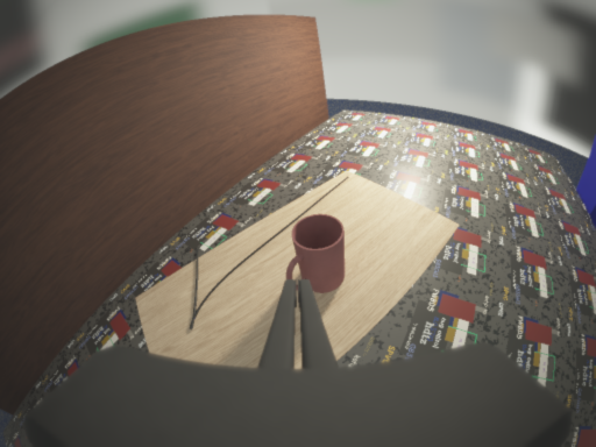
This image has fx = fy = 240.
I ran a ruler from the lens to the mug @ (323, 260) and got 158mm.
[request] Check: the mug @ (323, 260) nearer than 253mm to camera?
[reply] Yes.
